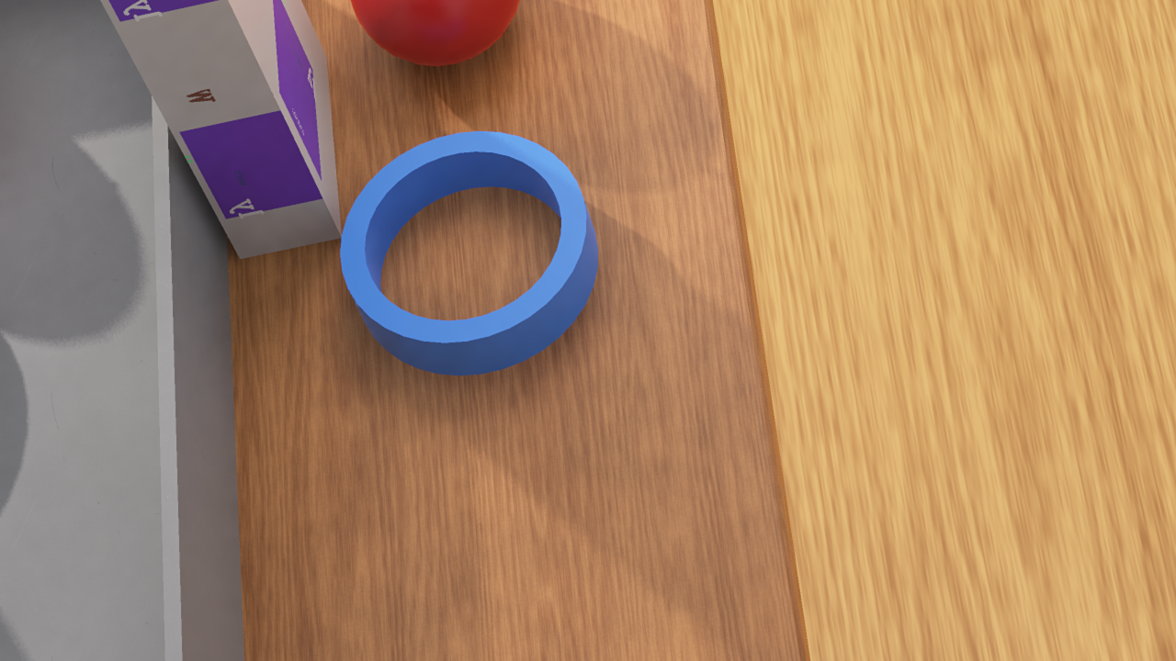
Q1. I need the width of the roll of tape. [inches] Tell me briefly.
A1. Around 3.7 inches, I'd say.

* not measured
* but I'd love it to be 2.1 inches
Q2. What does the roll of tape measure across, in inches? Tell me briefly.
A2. 3.7 inches

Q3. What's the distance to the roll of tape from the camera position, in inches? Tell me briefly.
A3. Estimated at 43.1 inches.

